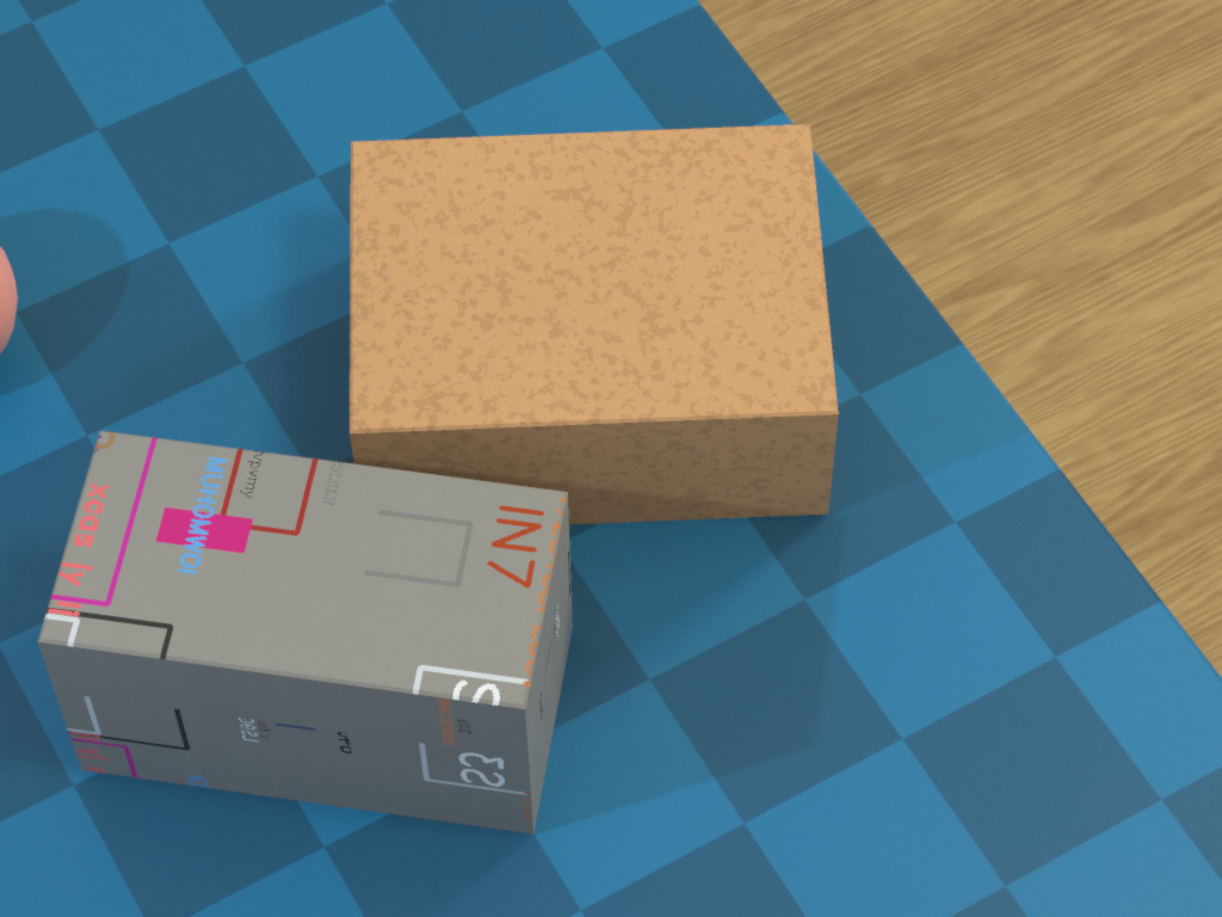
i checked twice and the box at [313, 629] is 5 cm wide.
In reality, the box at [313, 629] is 5 cm wide.
